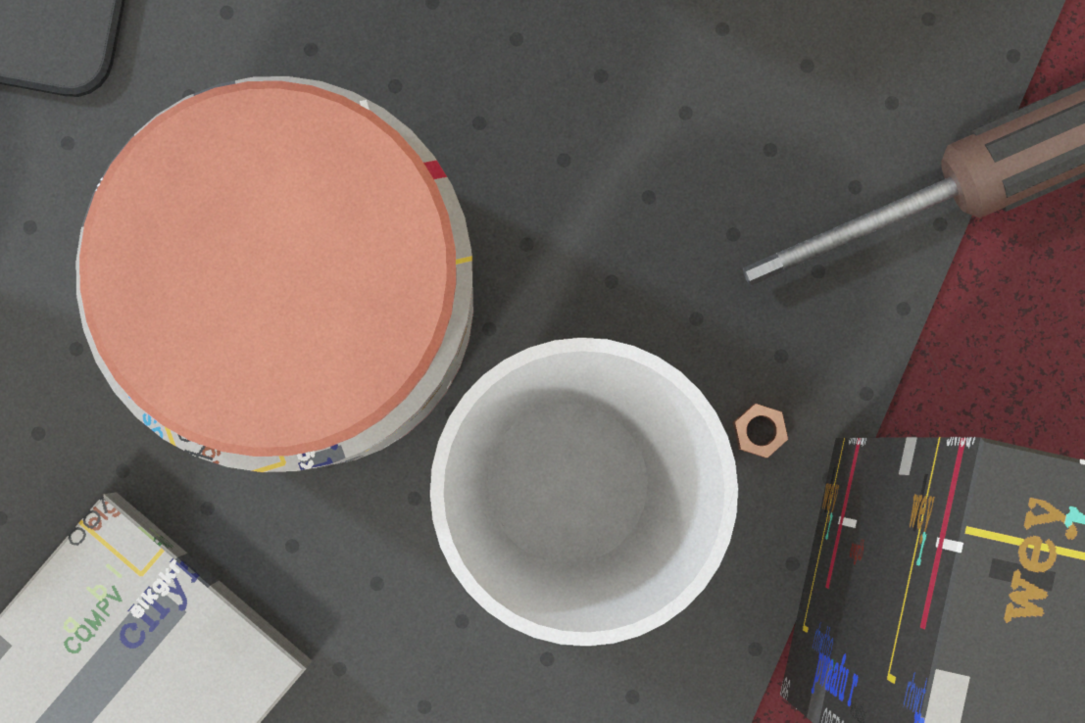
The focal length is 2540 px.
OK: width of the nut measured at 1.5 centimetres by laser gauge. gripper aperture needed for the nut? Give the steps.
Actual size ≈ 1.5 cm (your figure)
So the width is 1.5 cm.
